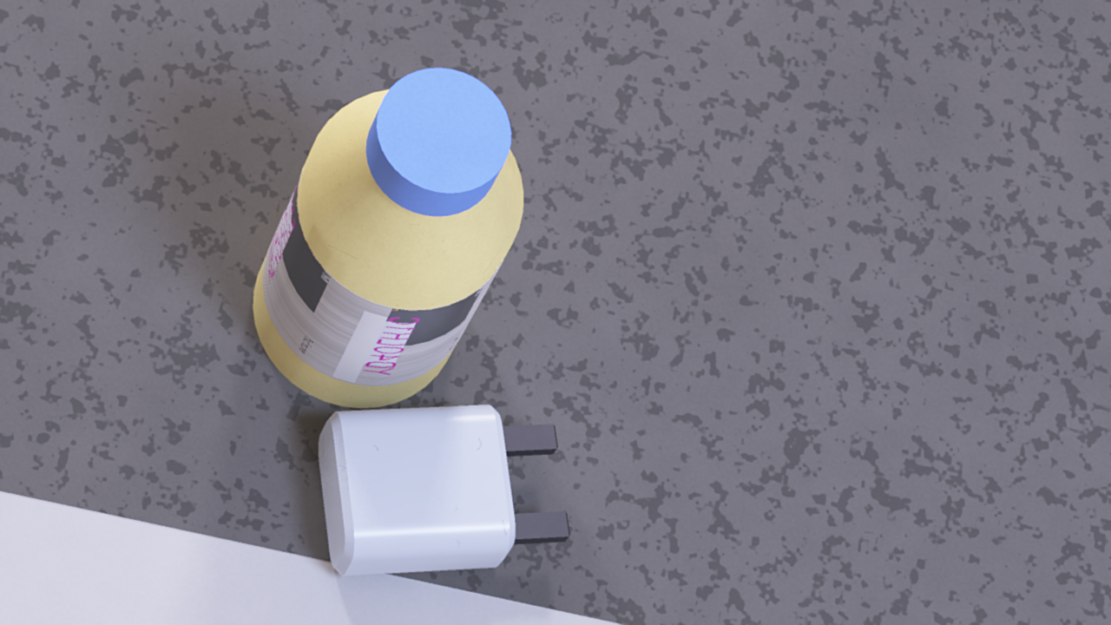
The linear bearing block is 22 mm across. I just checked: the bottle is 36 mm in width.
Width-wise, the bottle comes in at 36 mm.
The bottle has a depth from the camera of 685 mm.
